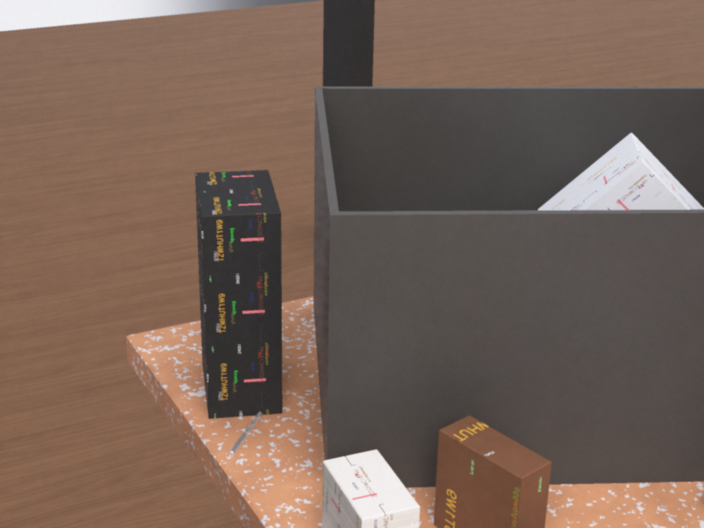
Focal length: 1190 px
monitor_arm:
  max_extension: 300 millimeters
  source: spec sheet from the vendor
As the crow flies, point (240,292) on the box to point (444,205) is 267 millimeters.
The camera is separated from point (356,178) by 1099 millimeters.
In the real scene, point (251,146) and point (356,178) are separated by 2712 millimeters, point to point.
